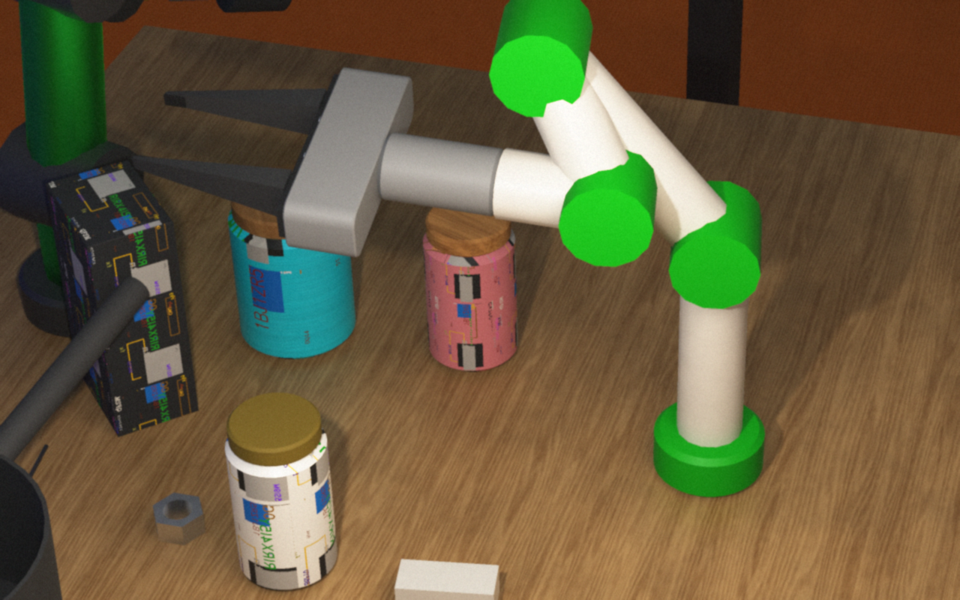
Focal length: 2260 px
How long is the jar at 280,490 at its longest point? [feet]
My estimate is 0.4 ft.
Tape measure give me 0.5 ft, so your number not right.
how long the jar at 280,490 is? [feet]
0.5 ft, as you mentioned.
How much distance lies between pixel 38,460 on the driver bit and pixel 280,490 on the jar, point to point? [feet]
Straight line: 1 ft.
